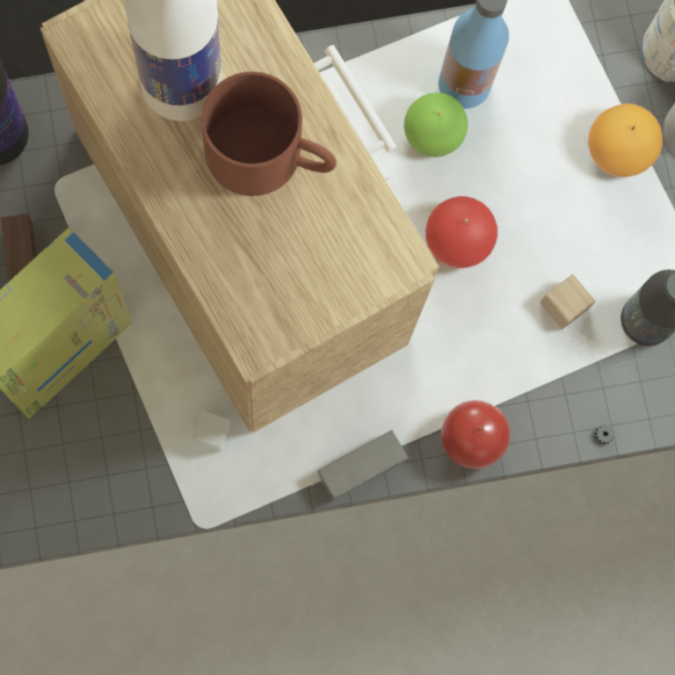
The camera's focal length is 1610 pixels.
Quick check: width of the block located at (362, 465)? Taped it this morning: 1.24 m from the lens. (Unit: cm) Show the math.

Depth = 124.0 cm, as given
Opposite edges: (354, 450), (370, 480)
Size in the image = √((370 - 354)² + (480 - 450)²) = 34 px
True size = depth · size in the image / focal length = 124.0 · 34 / 1610 = 2.6 cm
